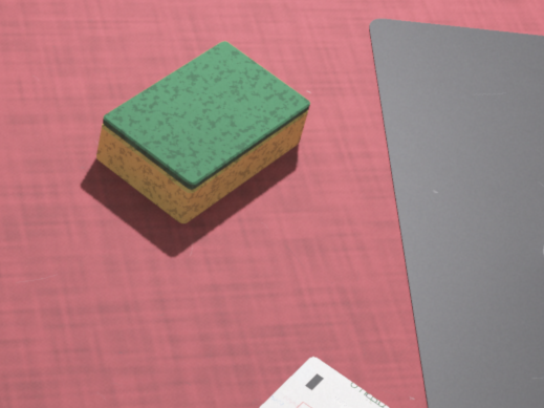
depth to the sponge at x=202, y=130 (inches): 45
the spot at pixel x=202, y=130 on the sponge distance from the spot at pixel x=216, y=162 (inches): 1
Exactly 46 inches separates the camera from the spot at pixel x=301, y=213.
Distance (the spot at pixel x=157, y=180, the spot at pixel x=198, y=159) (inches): 1
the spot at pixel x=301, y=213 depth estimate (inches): 46
